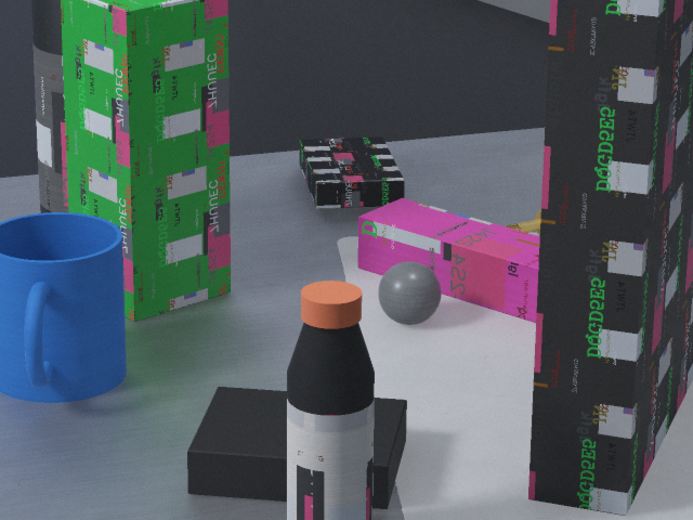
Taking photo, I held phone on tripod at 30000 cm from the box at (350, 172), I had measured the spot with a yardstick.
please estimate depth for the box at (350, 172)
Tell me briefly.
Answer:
Roughly 161 cm. The 30000 cm figure must have the wrong number or unit.
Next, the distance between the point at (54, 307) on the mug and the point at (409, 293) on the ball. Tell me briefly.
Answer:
I get 23.3 cm.
